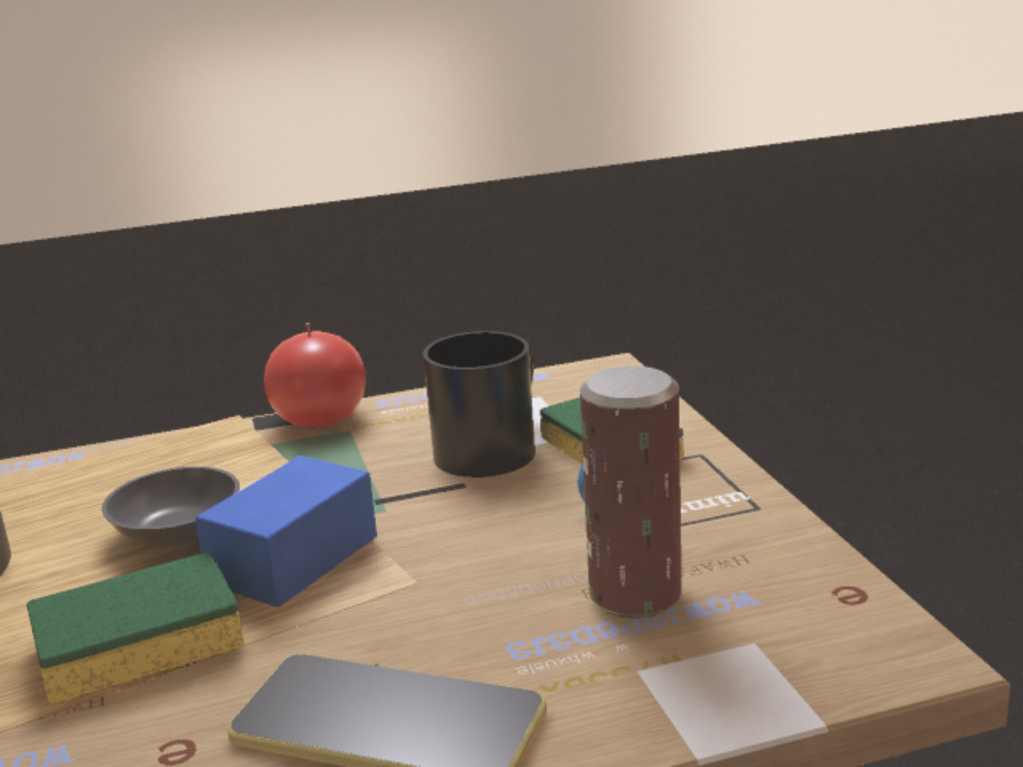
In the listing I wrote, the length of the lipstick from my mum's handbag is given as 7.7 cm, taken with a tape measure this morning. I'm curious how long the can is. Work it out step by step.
Depth ≈ 68.0 cm
Edge pixels: (628, 366), (634, 617)
Apparent span = √((634 - 628)² + (617 - 366)²) = 251 px
Focal length ≈ 1240 px
Physical span = depth · apparent span / focal length = 68.0 · 251 / 1240 = 13.8 cm
